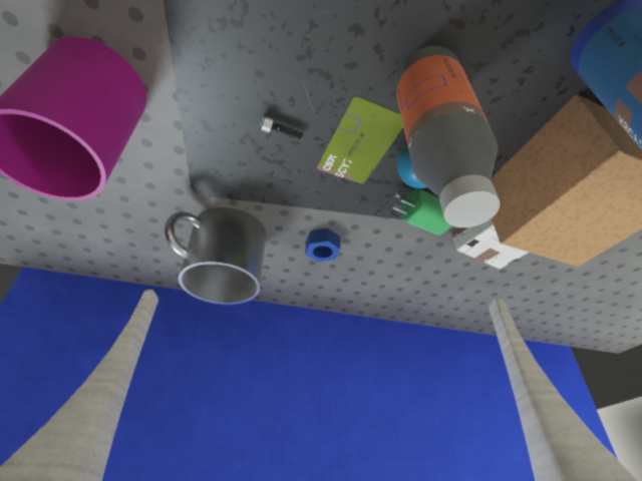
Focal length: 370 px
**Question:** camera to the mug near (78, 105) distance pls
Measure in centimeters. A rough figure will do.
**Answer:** 24 cm

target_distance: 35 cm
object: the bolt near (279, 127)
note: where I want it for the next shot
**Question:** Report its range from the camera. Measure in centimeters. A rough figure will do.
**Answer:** 32 cm

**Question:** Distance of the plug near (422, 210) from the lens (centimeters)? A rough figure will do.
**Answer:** 37 cm

